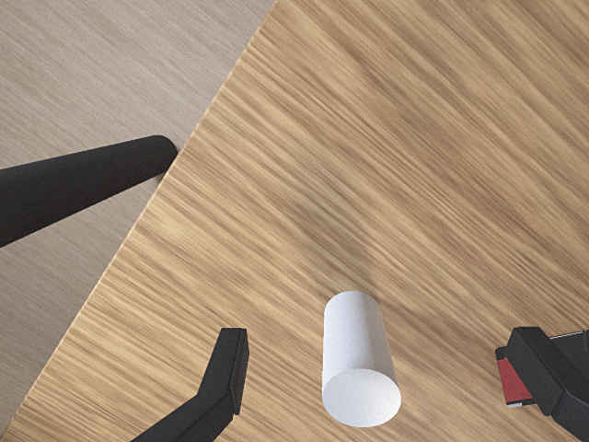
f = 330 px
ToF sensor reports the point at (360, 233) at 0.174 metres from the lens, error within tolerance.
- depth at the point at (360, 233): 0.174 metres
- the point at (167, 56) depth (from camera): 0.64 metres
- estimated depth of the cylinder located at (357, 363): 0.136 metres
